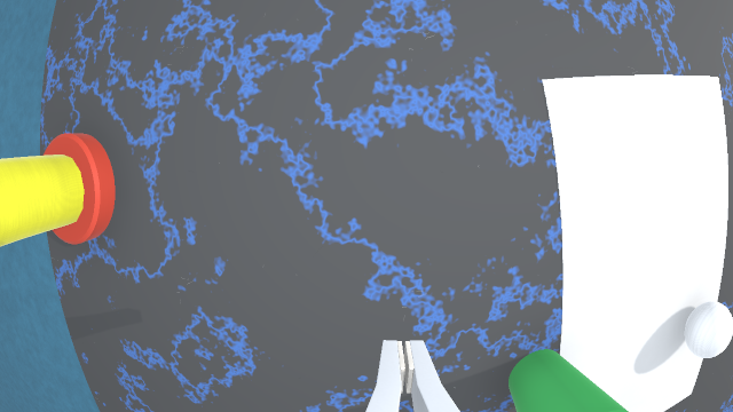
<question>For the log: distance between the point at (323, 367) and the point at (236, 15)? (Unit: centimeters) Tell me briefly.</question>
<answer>25.7 centimetres</answer>
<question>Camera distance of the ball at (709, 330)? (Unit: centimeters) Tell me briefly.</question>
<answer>The depth is 17.7 centimetres.</answer>
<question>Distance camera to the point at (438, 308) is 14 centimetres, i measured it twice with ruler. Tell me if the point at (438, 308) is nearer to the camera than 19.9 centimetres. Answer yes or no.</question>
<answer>yes</answer>
